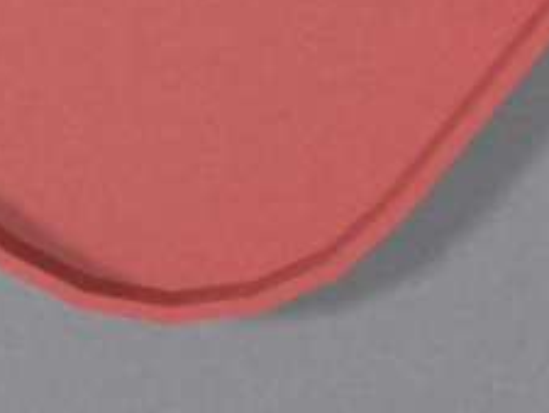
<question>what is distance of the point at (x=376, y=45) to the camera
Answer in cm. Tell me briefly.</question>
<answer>Looks like 16.8 centimeters.</answer>
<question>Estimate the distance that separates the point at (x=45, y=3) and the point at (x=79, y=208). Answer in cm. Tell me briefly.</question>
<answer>~2.9 centimeters</answer>
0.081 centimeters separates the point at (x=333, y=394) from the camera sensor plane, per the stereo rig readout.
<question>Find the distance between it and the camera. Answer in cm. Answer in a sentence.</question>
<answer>Roughly 18.3 centimeters. The 0.081 centimeters figure must have the wrong number or unit.</answer>
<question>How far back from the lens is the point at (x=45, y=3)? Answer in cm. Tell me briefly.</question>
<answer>16.6 centimeters from the camera.</answer>
